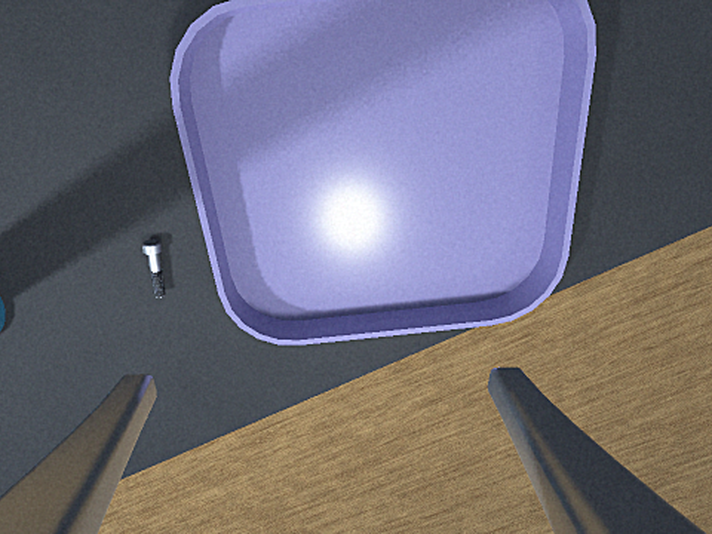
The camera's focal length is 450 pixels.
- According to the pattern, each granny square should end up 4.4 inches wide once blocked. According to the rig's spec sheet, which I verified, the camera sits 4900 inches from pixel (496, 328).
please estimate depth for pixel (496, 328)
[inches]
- That 4900 inches doesn't fit this picture. I'd estimate 59.4 inches.
